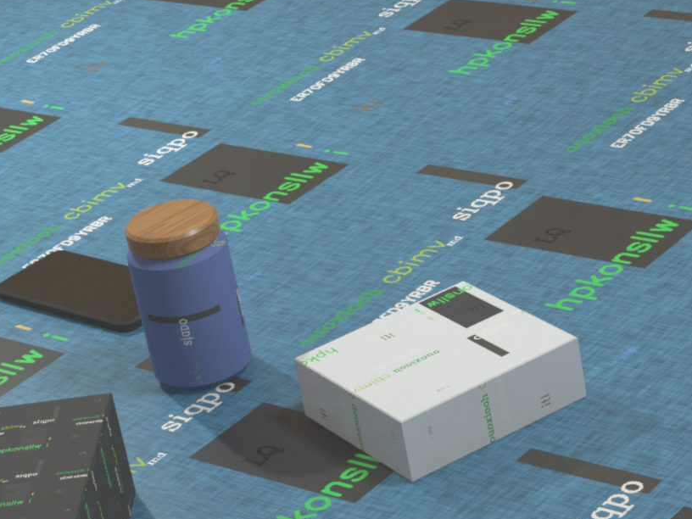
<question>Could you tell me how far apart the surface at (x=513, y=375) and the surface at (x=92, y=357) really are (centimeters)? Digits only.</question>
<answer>33</answer>
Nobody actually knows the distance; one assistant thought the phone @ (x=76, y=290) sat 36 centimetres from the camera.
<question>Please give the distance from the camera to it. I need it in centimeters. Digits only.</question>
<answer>177</answer>
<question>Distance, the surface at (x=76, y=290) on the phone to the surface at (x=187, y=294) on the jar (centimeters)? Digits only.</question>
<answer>21</answer>
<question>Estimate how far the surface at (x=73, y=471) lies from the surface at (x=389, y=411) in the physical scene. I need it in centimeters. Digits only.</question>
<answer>19</answer>
